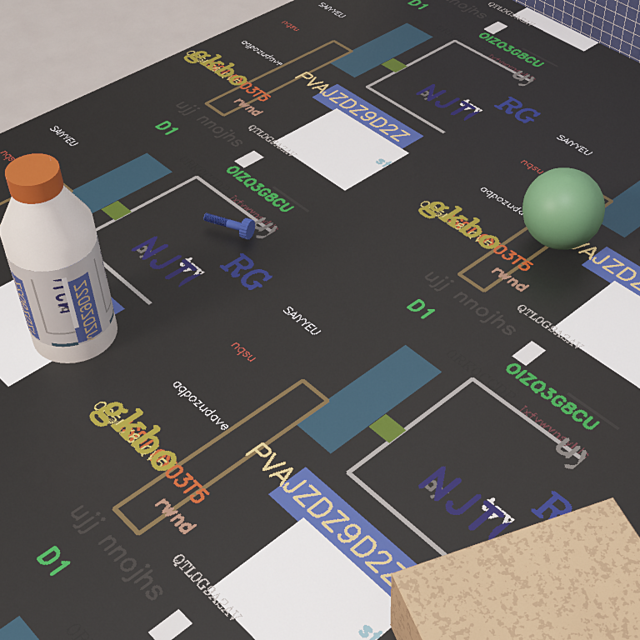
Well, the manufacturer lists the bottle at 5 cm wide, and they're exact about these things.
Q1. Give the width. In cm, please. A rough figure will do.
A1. 5

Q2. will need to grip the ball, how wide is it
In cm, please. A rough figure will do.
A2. 5

